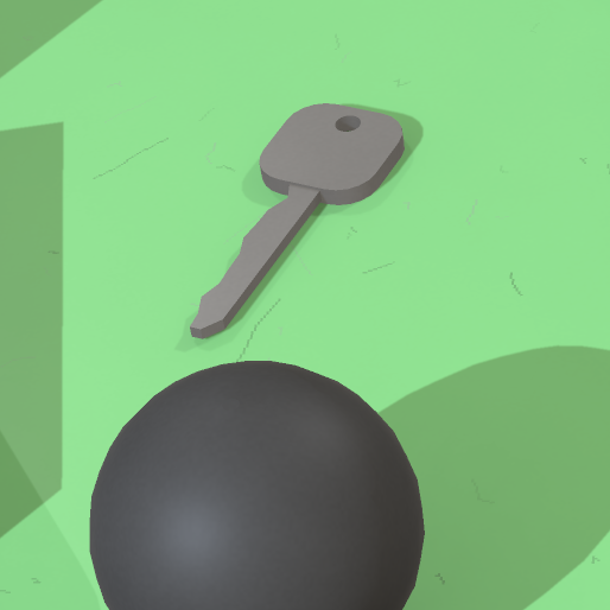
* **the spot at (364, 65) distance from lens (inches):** 22.8
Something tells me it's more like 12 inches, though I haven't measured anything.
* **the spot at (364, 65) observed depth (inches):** 22.8
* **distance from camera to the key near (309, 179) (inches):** 21.8
